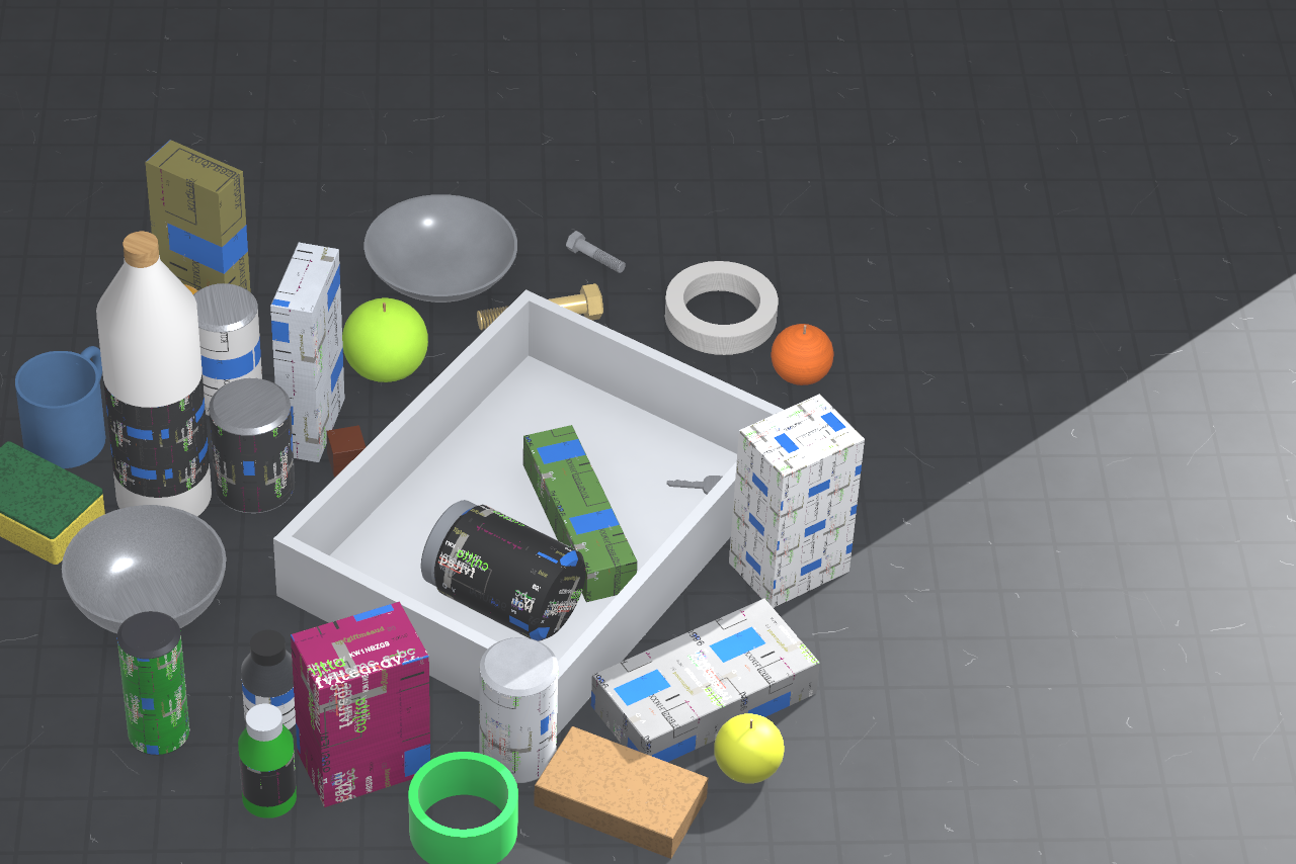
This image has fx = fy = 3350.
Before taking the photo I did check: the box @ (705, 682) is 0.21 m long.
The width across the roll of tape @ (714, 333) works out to 0.12 m.
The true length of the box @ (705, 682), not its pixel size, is 0.21 m.
